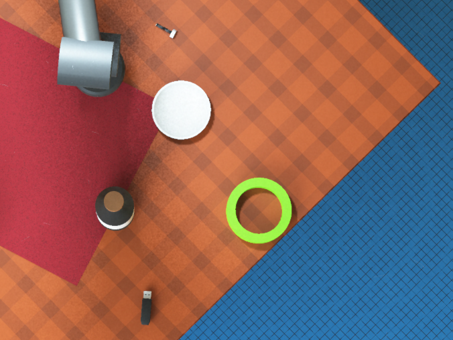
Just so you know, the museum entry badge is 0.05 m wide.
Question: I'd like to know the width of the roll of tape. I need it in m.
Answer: The roll of tape has a width of 0.1 m.

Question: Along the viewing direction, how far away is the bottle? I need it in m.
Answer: The bottle is at a depth of 3.43 m.

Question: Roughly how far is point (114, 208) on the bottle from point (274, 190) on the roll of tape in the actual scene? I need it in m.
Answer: The vector from point (114, 208) on the bottle to point (274, 190) on the roll of tape has a length of 0.33 m.

